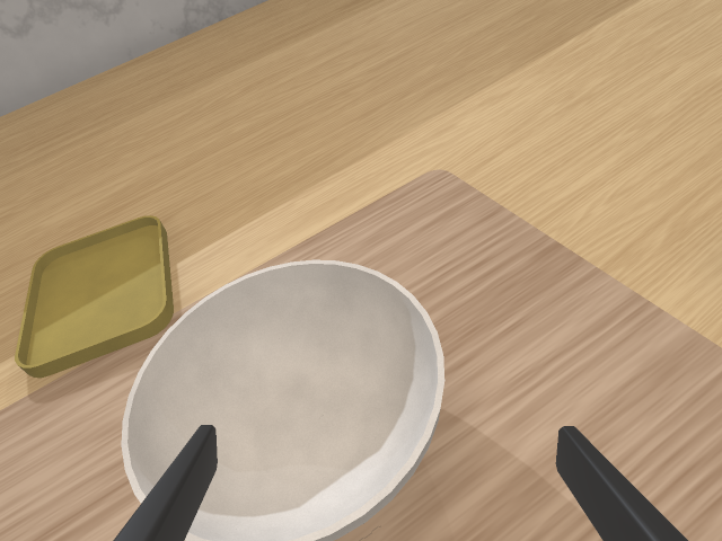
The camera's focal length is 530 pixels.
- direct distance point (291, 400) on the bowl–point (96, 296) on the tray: 20 centimeters
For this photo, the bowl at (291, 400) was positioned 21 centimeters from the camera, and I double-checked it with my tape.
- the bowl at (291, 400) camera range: 21 centimeters
